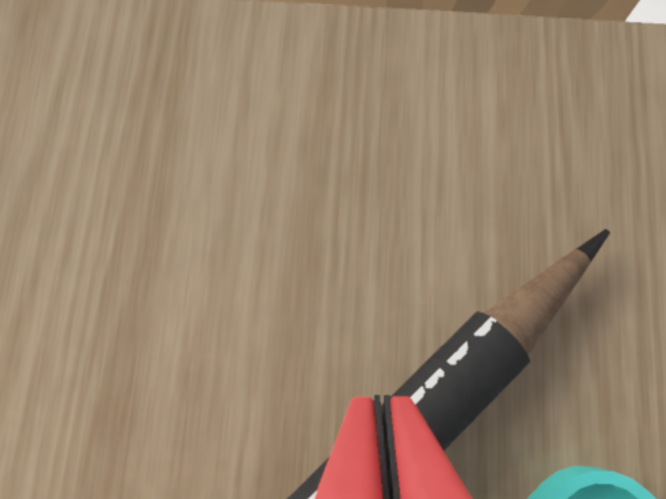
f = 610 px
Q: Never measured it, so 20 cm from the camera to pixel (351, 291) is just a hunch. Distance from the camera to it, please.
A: 16.4 cm
